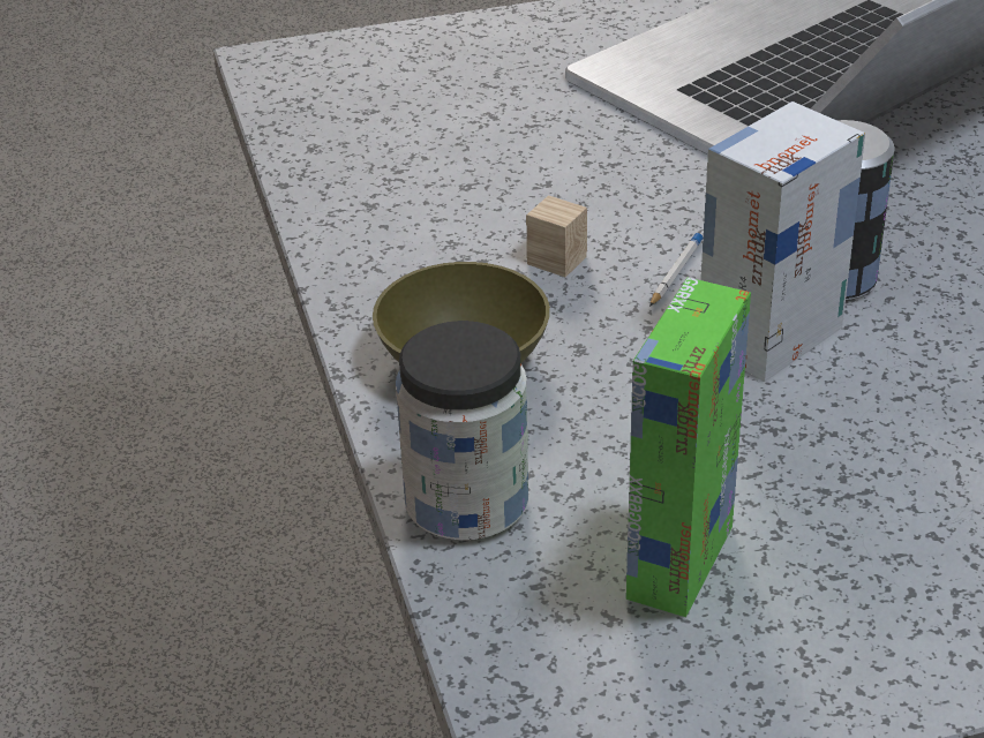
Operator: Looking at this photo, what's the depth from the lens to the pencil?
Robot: 132.5 cm
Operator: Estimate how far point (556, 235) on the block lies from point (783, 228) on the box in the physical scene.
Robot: 21.9 cm
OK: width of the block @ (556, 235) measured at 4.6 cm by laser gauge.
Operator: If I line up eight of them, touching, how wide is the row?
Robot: 36.8 cm
